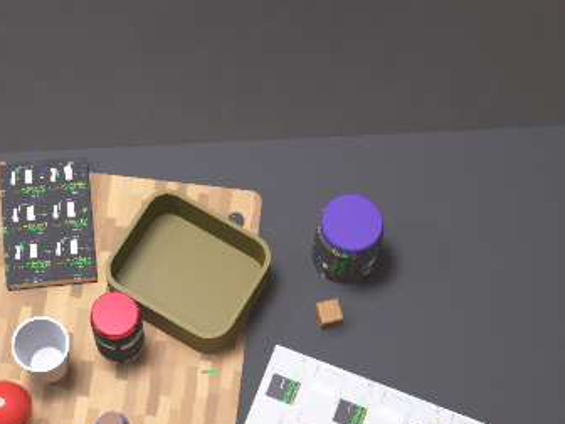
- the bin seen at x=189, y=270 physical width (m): 0.2
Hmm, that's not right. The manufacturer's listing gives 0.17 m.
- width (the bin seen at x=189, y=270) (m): 0.17
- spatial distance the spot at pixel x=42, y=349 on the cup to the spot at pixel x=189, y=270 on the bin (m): 0.19
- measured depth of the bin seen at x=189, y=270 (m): 1.54
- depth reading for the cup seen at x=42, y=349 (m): 1.51
